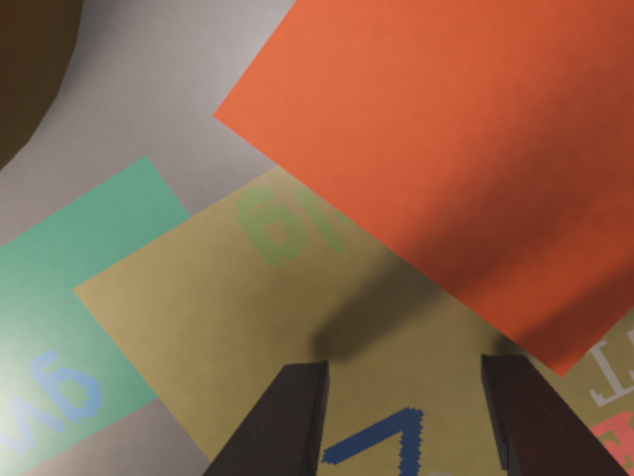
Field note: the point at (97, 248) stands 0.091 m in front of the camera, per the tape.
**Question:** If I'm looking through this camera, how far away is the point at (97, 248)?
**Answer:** 0.091 m

